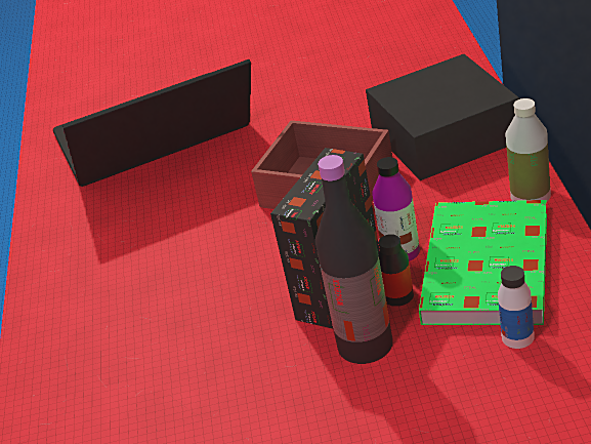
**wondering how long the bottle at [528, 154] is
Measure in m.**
0.16 m.

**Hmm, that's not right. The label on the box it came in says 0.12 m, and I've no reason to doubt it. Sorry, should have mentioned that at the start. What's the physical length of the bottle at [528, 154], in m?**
You said it's 0.12 m.

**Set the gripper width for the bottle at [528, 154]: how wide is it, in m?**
0.04 m

